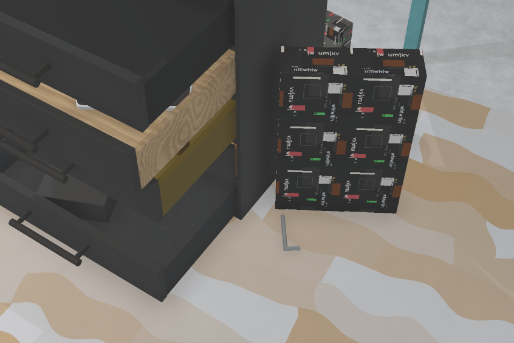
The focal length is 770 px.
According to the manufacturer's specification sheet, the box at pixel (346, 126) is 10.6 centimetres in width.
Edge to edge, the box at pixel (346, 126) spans 10.6 centimetres.
